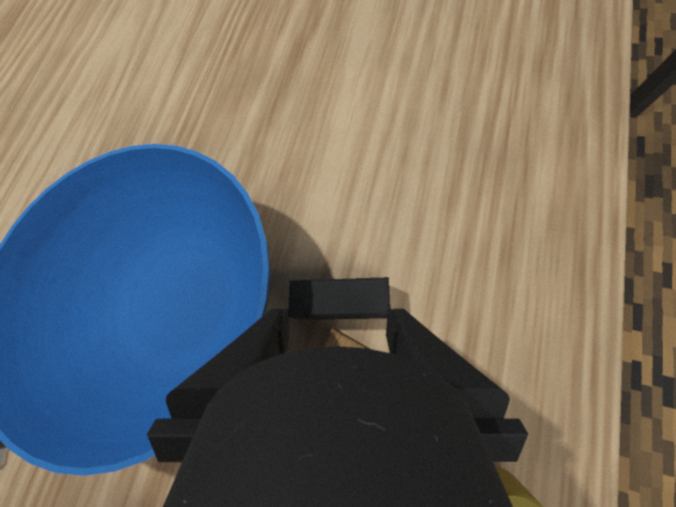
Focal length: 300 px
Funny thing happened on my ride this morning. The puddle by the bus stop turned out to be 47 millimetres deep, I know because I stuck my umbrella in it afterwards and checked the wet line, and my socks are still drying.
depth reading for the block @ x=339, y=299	178 millimetres.
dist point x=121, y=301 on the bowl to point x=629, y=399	1283 millimetres.
